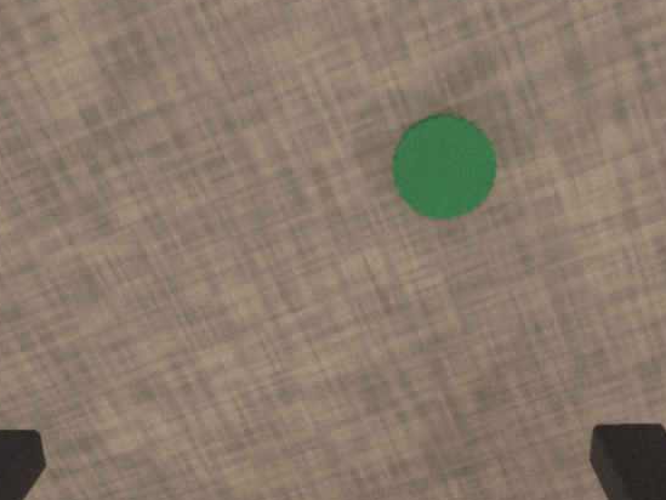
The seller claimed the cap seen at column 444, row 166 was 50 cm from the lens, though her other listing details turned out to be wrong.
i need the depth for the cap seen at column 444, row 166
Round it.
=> 38 cm.
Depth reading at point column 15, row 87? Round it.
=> 39 cm.
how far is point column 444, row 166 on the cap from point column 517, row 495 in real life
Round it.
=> 22 cm.
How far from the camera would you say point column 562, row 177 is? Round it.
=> 39 cm.
